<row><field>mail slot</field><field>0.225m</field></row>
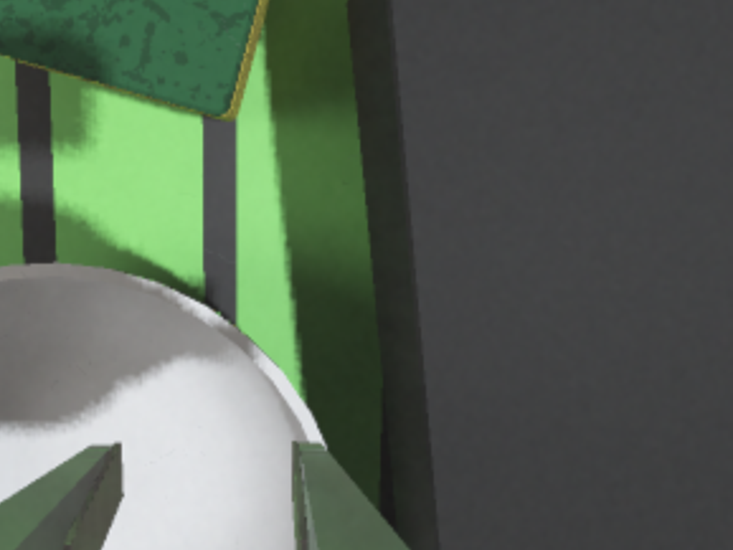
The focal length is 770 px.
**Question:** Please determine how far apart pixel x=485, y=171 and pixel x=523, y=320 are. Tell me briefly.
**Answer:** Around 0.028m.

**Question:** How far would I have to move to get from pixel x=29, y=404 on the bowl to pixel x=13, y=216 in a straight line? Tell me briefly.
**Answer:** Around 0.052m, point to point.

